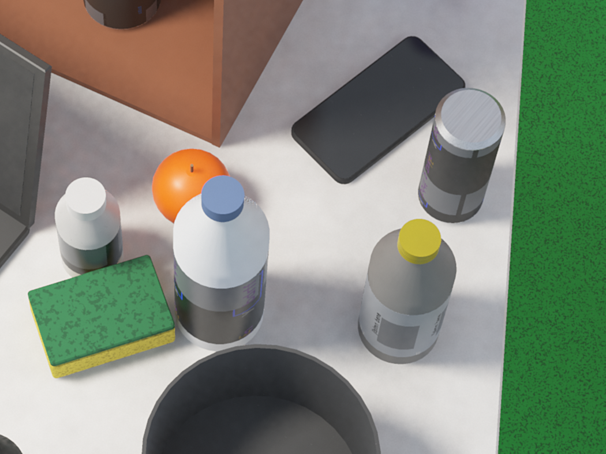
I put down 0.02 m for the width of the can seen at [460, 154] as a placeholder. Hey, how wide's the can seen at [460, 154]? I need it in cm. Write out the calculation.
Distance ≈ 148.6 cm
Endpoints: (427, 147), (494, 164)
Span in pixels = sqrt((494 - 427)^2 + (164 - 147)^2) = 69 px
Focal length ≈ 1960 px
Physical span = distance * span in pixels / focal length = 148.6 * 69 / 1960 = 5.2 cm
